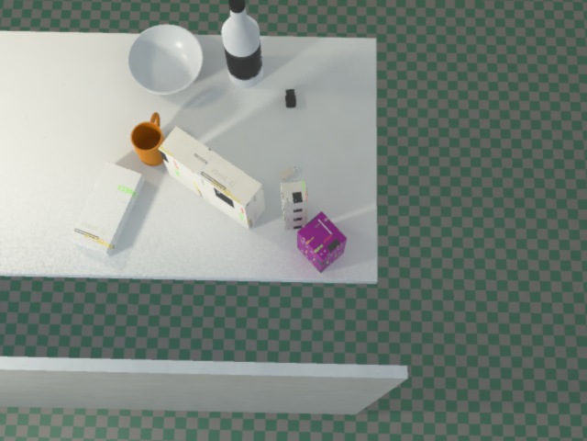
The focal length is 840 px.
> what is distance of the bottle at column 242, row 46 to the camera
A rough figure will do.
Around 1.7 meters.
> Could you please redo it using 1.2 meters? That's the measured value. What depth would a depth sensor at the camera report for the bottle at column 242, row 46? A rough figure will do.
1.2 meters.
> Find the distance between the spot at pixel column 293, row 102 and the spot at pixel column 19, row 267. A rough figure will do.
Around 0.5 meters.
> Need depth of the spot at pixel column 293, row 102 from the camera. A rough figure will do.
Around 1.3 meters.
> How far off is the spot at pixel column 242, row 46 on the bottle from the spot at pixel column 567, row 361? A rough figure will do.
Around 1 meter.
